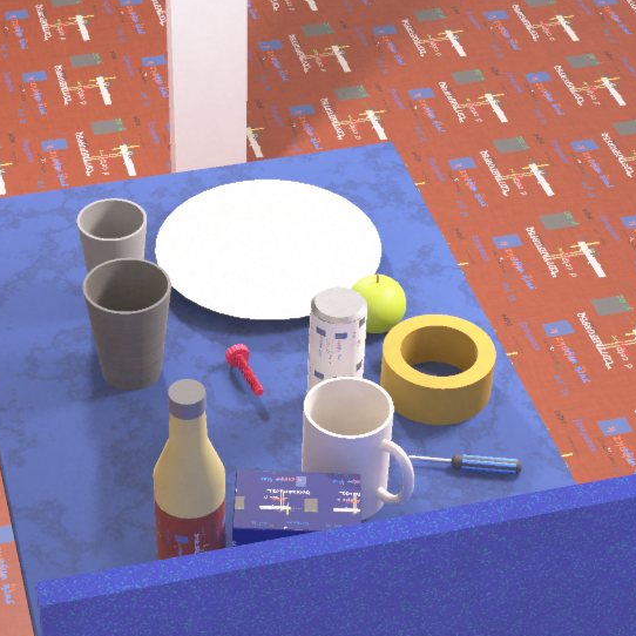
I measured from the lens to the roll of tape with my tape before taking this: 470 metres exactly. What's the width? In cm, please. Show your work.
470 metres can't be right, so I'll go by the picture.
Distance from the camera ≈ 166.8 cm
Edges: (381, 365), (492, 373)
Size in the image = √((492 - 381)² + (373 - 365)²) = 111 px
Focal length ≈ 1720 px
Physical size = distance from the camera × size in the image / focal length = 166.8 × 111 / 1720 = 10.8 cm
